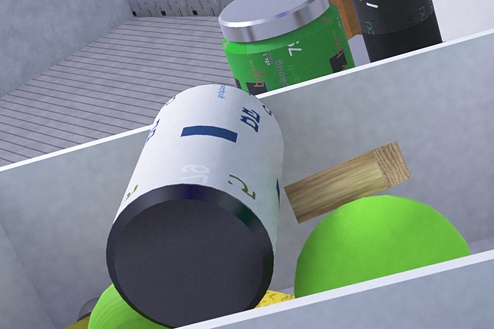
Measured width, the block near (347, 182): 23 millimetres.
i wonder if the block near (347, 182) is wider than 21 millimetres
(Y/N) Y
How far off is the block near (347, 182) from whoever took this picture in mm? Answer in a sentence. The depth is 584 millimetres.
